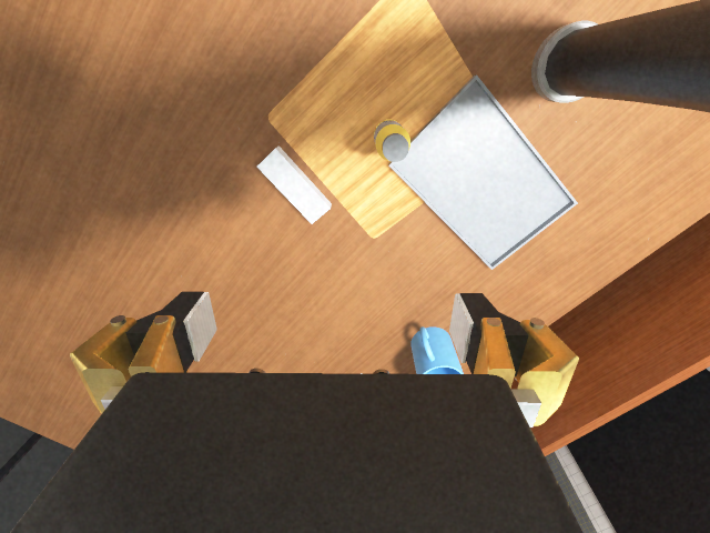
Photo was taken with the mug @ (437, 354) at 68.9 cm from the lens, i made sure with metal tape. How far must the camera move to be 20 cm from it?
48.9 cm
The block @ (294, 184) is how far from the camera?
59.8 cm
